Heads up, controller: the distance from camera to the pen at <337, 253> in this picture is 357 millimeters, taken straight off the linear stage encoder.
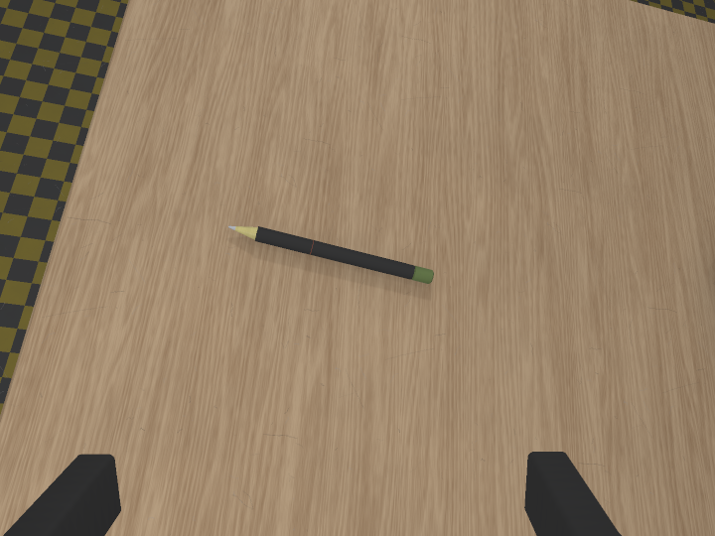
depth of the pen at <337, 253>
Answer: 357 millimeters
